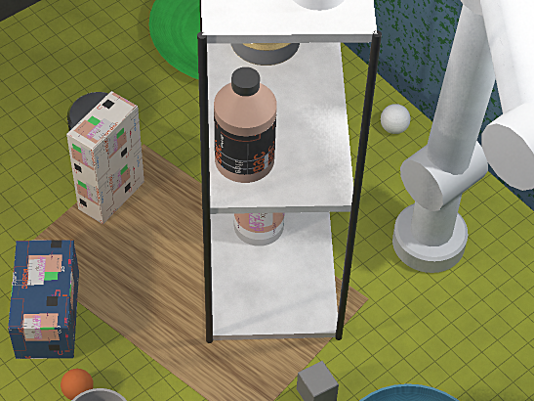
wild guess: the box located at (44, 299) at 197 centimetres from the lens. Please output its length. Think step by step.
Depth ~ 170.1 cm
Opposite edges: (40, 357), (47, 240)
Size in the image = sqrt((47 - 40)**2 + (357 - 240)**2) = 117 px
Focal length ~ 1350 px
Actual size = depth * size in the image / focal length = 170.1 * 117 / 1350 = 14.7 cm
